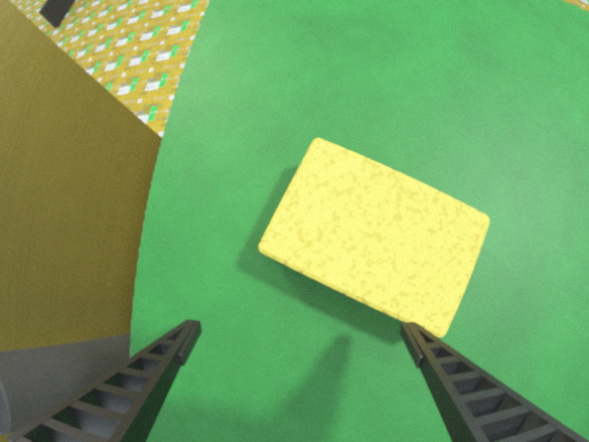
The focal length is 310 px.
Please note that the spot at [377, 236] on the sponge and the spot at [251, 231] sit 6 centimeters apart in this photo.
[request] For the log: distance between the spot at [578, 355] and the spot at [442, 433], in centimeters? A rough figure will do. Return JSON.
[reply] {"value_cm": 9}
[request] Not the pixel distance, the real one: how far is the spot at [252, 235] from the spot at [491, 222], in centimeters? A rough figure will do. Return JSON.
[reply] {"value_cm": 11}
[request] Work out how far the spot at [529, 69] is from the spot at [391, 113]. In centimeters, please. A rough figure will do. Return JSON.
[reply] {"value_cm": 10}
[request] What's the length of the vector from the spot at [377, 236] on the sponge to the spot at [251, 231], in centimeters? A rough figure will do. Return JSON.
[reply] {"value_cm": 6}
